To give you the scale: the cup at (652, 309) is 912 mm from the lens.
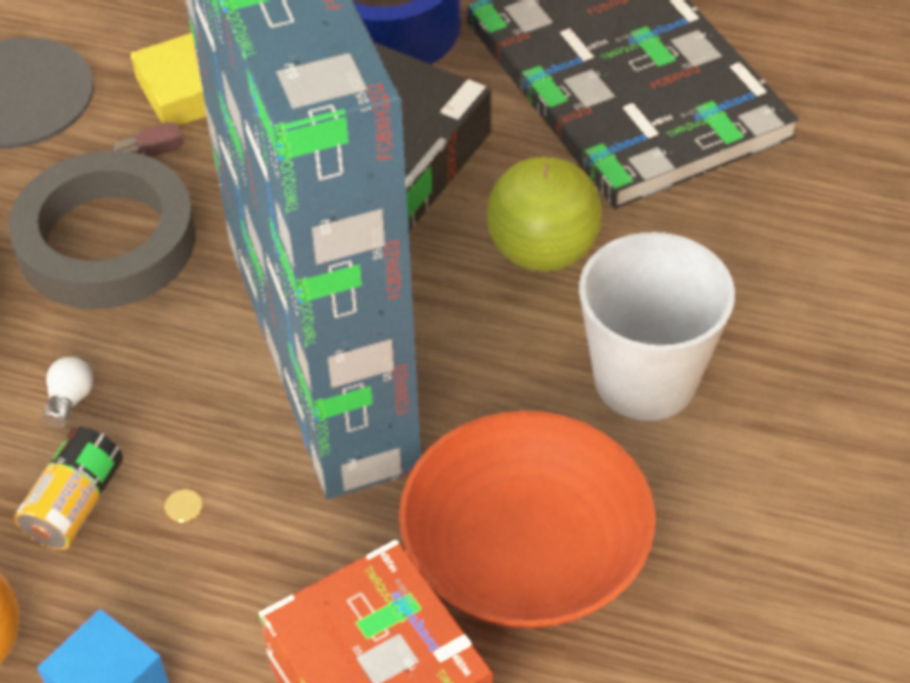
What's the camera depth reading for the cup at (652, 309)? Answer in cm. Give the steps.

Depth = 91.2 cm (given)
There's nothing to calculate: the depth is 91.2 cm.
